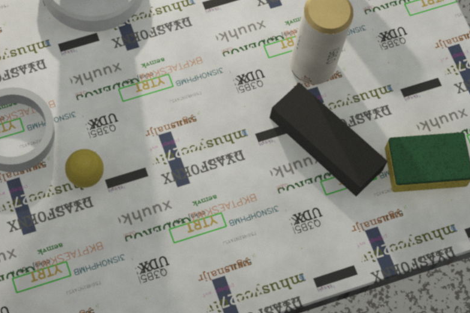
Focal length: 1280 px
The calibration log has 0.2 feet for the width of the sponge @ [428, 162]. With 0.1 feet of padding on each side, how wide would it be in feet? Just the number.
0.4
